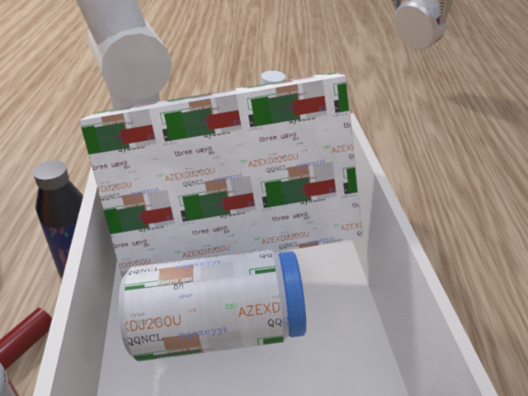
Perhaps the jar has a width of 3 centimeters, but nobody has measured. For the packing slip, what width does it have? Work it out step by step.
Depth ≈ 39.8 cm
Edges: (205, 258), (217, 351)
Size in the image = √((217 - 205)² + (351 - 258)²) = 94 px
Focal length ≈ 480 px
Real size = depth × size in the image / focal length = 39.8 × 94 / 480 = 7.8 cm
